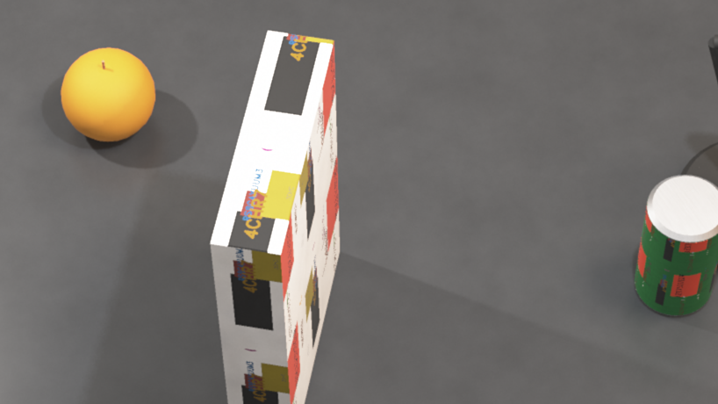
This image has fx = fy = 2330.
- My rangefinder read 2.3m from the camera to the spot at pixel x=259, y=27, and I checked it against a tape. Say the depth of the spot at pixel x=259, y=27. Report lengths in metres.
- 2.3m
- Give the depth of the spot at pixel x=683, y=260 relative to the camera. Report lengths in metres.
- 2.03m
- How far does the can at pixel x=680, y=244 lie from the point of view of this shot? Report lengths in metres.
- 2.01m
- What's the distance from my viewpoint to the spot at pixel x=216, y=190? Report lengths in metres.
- 2.19m
